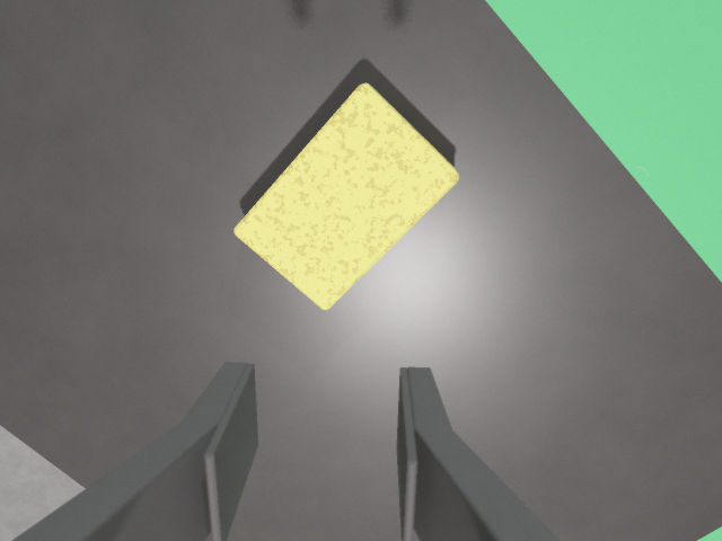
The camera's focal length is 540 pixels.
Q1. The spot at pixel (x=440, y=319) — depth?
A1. 358 millimetres

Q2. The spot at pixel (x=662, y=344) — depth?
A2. 354 millimetres

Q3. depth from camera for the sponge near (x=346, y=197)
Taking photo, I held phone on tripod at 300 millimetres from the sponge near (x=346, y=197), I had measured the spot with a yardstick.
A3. 300 millimetres

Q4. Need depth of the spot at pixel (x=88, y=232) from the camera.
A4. 347 millimetres

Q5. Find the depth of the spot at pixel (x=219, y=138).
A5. 321 millimetres

